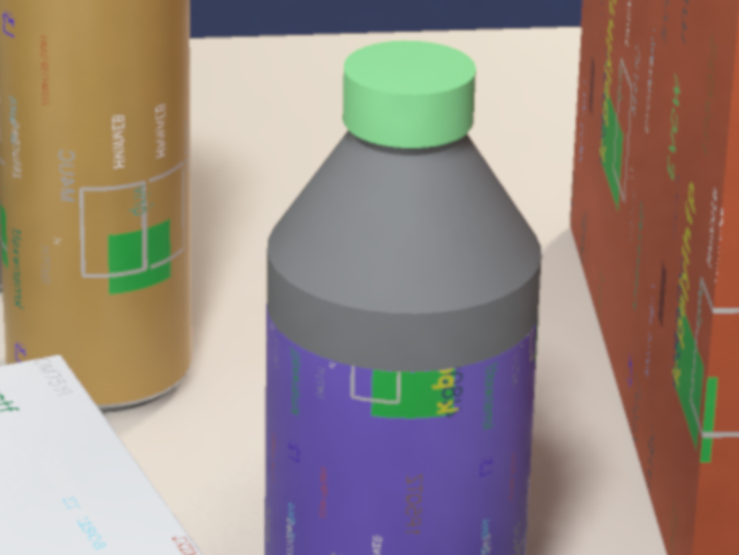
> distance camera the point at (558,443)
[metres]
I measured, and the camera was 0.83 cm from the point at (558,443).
About 0.834 meters, going by the photo. Is 0.83 cm a typo?
